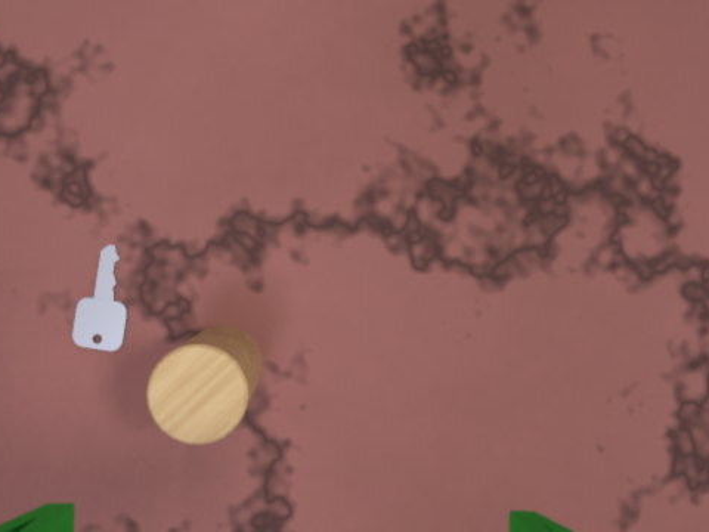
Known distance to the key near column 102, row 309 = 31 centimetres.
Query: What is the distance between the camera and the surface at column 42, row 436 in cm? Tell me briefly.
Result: That's 31.2 centimetres.
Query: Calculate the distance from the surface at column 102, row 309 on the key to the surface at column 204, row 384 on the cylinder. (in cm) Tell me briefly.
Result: 9.5 centimetres
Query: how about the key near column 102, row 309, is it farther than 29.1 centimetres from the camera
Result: yes
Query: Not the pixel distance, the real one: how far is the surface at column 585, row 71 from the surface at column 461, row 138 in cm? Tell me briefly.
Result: Straight line: 7.1 centimetres.
